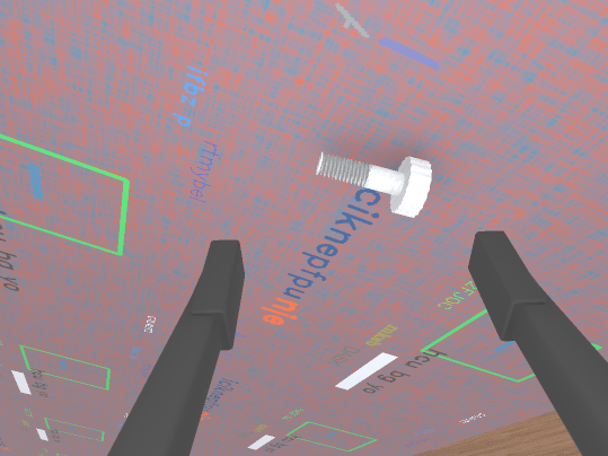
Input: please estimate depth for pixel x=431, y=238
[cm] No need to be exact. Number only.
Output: 18
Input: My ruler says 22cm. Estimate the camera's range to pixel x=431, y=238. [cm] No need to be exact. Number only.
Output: 22
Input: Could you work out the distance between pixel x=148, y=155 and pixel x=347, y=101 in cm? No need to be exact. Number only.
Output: 10
